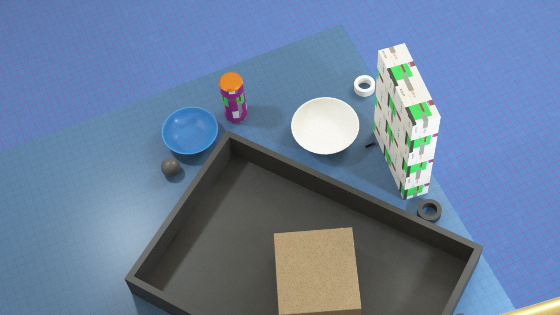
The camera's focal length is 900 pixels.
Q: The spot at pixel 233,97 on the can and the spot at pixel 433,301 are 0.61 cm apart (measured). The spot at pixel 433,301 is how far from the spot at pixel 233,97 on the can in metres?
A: About 0.61 m, going by the photo. Is 0.61 cm a typo?
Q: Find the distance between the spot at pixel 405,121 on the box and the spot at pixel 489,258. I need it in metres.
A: 1.2 m
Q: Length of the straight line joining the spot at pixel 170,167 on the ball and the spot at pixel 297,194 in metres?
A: 0.28 m
